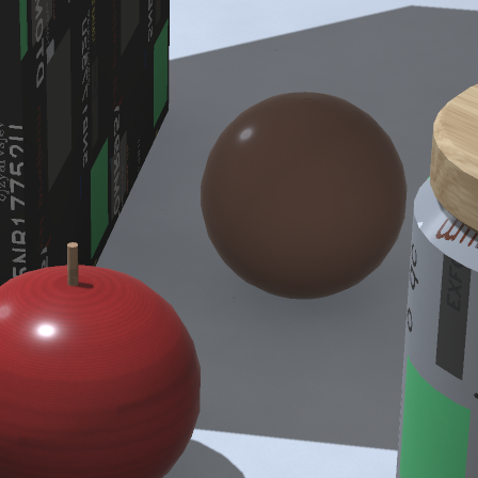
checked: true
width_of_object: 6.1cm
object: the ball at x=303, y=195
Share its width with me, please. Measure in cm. 6.1cm
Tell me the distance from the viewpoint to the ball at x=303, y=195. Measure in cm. about 72.1cm
